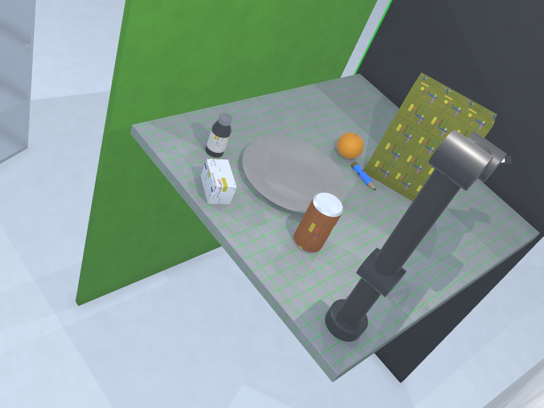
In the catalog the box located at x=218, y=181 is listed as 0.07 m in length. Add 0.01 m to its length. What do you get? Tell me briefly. That comes to 0.08 m.
